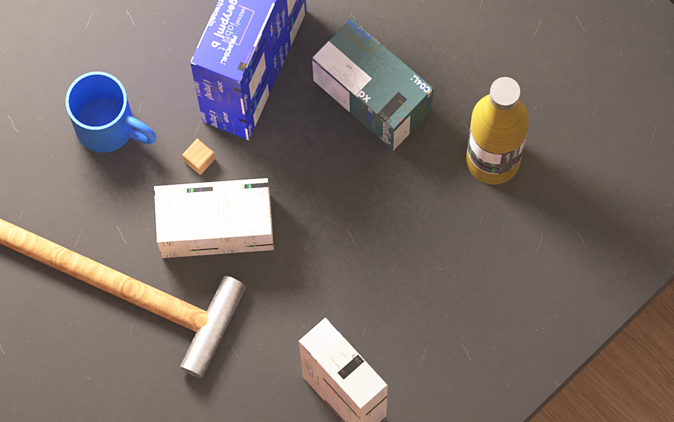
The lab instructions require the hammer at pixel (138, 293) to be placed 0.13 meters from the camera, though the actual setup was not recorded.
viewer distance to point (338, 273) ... 2.64 meters
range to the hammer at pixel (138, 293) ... 2.61 meters
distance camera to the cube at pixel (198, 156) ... 2.65 meters
